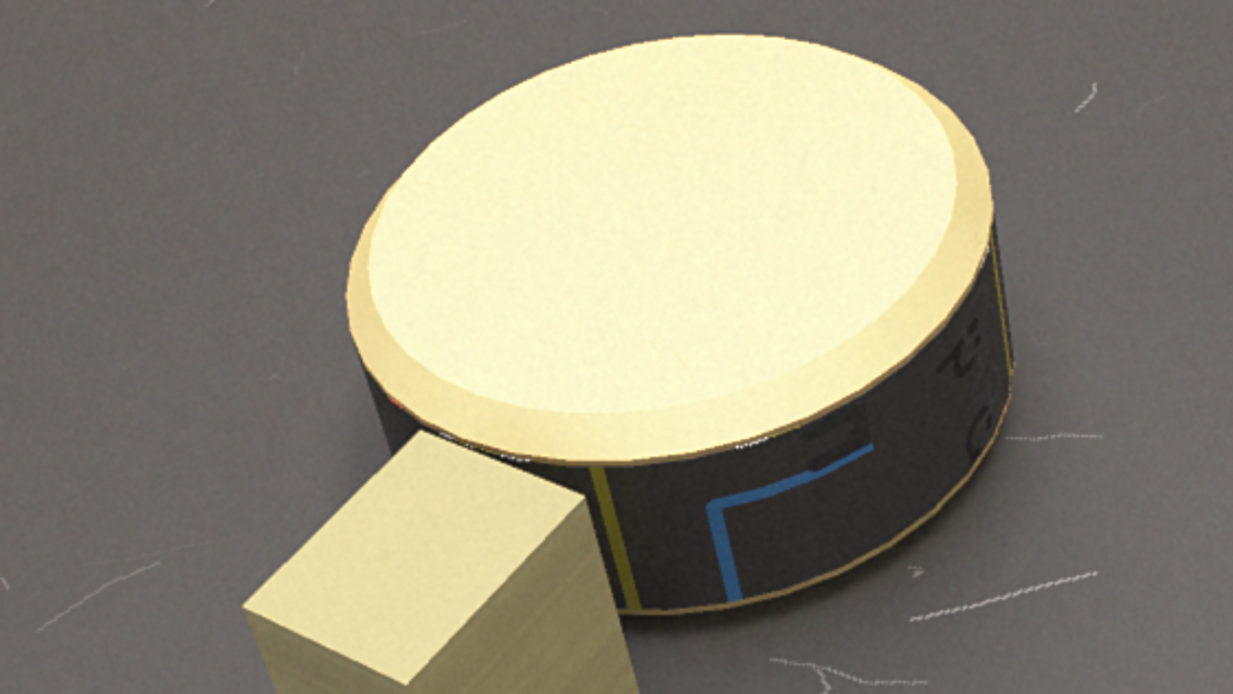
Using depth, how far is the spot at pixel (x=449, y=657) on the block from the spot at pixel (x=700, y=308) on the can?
6.1 cm

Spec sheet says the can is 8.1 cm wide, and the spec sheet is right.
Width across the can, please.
8.1 cm

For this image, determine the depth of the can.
34.2 cm

